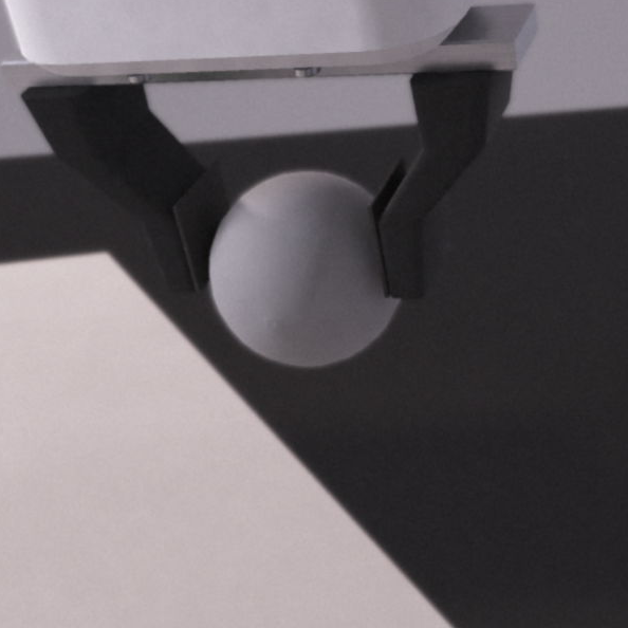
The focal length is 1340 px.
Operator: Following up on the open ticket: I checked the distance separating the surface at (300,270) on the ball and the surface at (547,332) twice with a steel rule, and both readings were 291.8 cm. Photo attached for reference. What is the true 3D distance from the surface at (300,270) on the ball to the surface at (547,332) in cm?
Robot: 291.8cm
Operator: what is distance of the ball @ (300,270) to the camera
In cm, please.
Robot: 24.8cm
